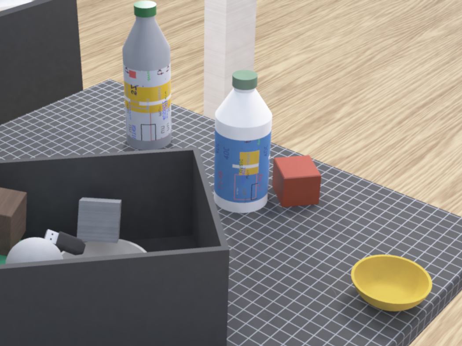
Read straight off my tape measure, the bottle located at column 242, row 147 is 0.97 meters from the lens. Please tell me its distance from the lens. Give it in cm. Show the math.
Distance from the camera = 97.0 cm (from the question)
No estimate is needed, so the answer is 97.0 cm.
